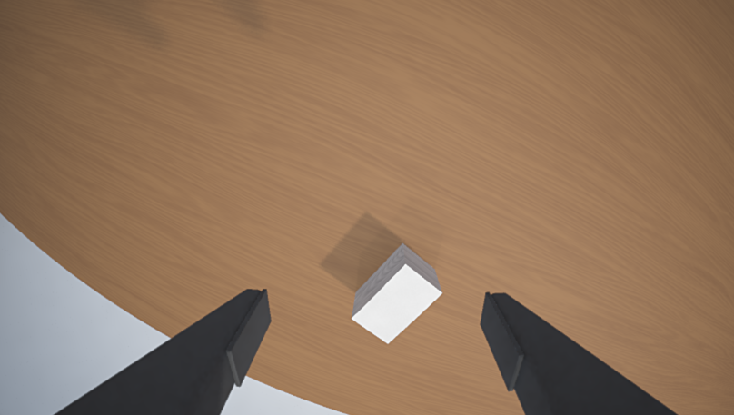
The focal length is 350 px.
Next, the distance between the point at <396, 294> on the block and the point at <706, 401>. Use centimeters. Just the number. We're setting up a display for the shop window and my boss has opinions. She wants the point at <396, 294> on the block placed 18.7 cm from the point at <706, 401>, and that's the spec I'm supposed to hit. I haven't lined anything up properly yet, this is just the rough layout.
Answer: 57.6
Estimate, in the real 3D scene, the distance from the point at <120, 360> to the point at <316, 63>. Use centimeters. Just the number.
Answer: 183.6
